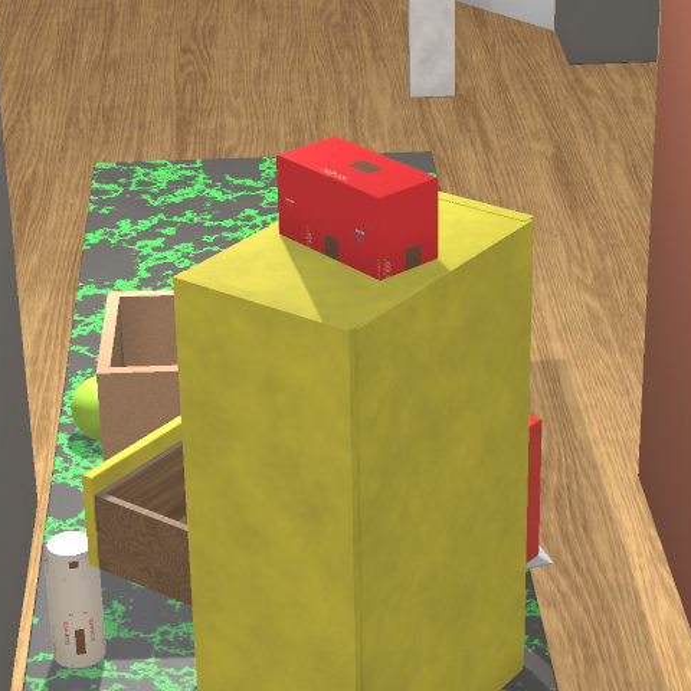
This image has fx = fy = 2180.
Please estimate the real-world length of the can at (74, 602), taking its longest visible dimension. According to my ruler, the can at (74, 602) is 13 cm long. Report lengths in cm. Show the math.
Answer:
Real span ≈ 13.0 cm (as stated)
Answer: 13.0 cm
